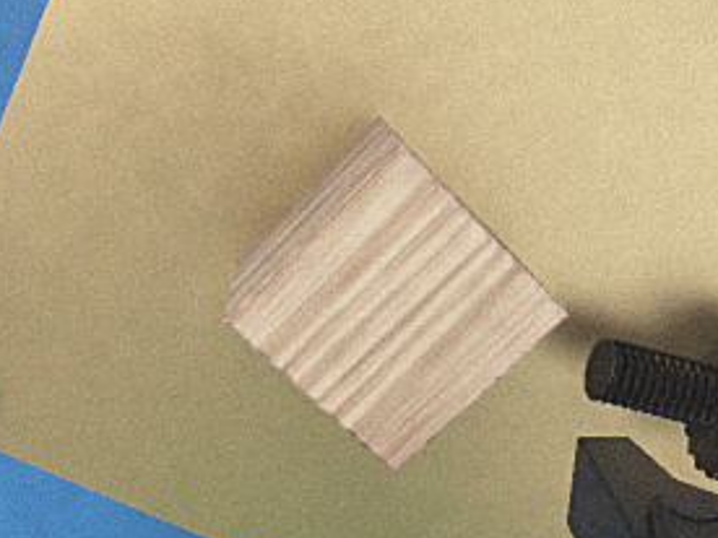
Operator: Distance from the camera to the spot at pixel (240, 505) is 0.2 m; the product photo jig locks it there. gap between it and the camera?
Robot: The camera is separated from the spot at pixel (240, 505) by 0.2 m.
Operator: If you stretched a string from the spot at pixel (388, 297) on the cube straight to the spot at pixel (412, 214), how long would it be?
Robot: A straight line from the spot at pixel (388, 297) on the cube to the spot at pixel (412, 214) would be 0.013 m long.
